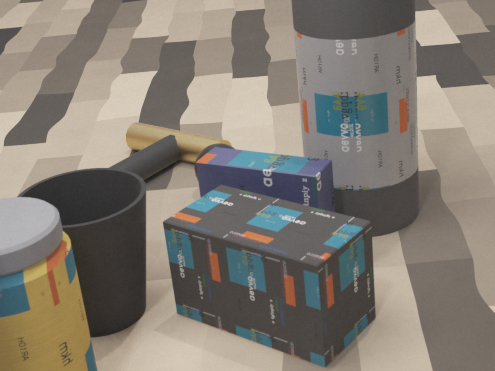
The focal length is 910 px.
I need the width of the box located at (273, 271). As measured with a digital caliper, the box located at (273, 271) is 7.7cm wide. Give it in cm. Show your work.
True size = 7.7 cm, as given
No estimate is needed, so the answer is 7.7 cm.
